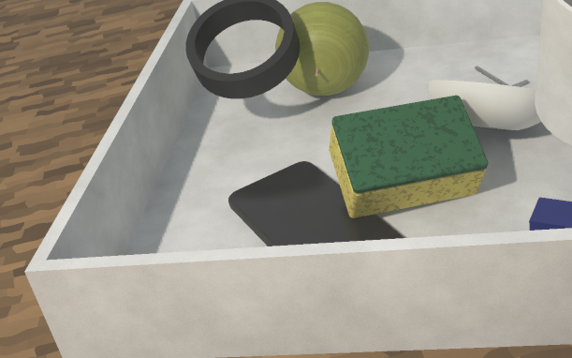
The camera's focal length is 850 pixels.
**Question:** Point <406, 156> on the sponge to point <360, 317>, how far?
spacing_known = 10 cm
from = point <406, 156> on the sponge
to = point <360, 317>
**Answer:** 10 cm.

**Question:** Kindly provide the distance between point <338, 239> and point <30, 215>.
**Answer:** 20 cm.

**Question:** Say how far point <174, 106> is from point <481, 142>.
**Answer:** 20 cm.

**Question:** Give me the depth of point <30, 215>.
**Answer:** 52 cm.

